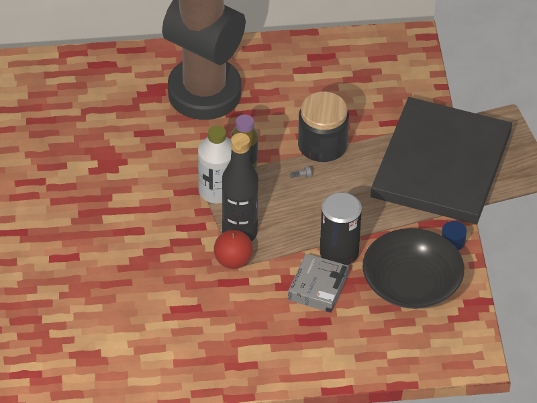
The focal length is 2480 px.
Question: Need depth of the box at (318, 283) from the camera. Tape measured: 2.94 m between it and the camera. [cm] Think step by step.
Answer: Distance ≈ 294.0 cm, as given
No estimate is needed, so the answer is 294.0 cm.
